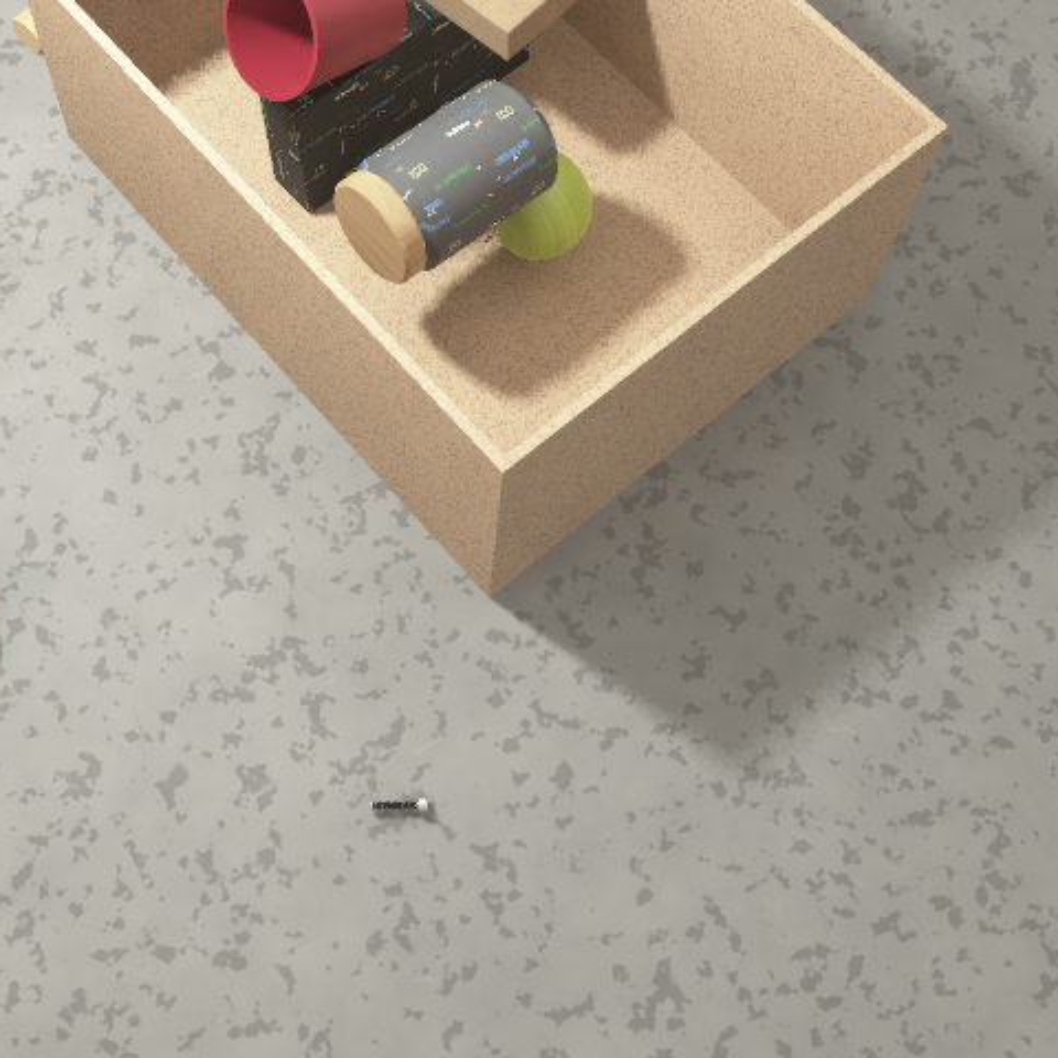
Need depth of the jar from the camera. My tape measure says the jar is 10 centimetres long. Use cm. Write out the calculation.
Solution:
Actual size ≈ 10.0 cm (given)
Edges: (354, 244), (542, 118)
Size in the image = √((542 - 354)² + (244 - 118)²) = 226 px
Focal length ≈ 1750 px
Depth = focal length · actual size / size in the image = 1750 · 10.0 / 226 = 77.4 cm
